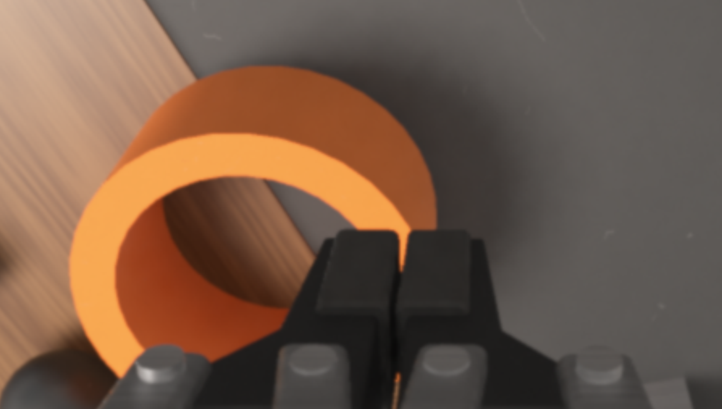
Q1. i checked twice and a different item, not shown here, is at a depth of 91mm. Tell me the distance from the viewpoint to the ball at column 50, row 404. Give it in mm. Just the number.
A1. 343

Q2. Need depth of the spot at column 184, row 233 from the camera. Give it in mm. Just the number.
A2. 348

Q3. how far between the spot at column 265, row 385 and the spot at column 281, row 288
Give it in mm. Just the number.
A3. 249

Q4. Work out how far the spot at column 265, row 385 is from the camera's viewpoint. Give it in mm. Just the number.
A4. 106

